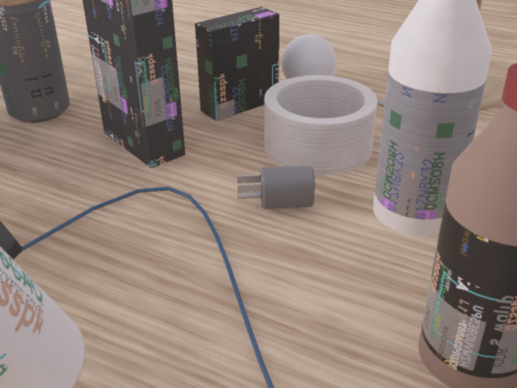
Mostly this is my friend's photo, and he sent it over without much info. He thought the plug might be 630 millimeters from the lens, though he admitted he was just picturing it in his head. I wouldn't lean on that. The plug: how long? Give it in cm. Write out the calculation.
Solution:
Depth ≈ 47.6 cm
Edges: (238, 189), (314, 185)
Size in the image = √((314 - 238)² + (189 - 185)²) = 76 px
Focal length ≈ 640 px
True size = depth × size in the image / focal length = 47.6 × 76 / 640 = 5.7 cm
